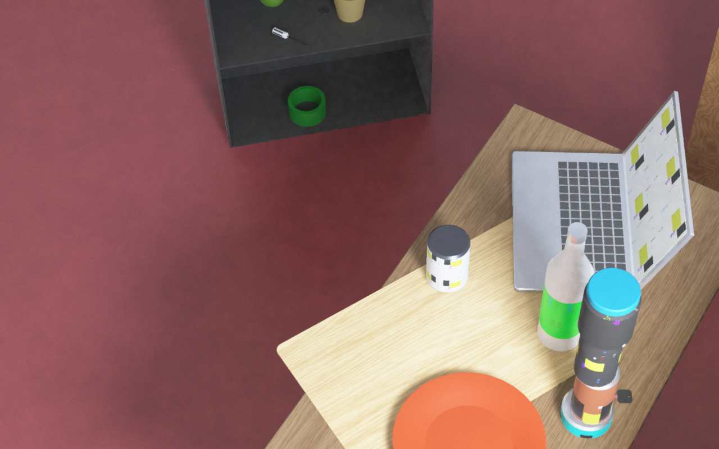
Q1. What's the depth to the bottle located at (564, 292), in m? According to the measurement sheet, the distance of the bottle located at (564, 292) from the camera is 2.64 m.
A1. 2.64 m.

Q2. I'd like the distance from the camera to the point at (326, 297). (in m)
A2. 3.84 m.

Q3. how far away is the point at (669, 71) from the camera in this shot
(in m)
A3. 4.3 m.

